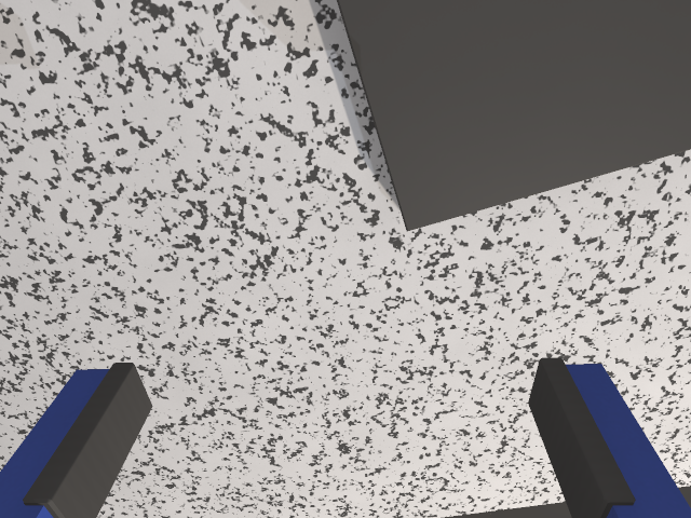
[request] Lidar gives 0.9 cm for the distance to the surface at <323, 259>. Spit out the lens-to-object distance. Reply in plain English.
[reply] It looks closer to 23.1 cm, so I'd double-check that 0.9 cm.
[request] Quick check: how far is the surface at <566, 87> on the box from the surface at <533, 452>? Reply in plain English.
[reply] Straight line: 24.7 cm.
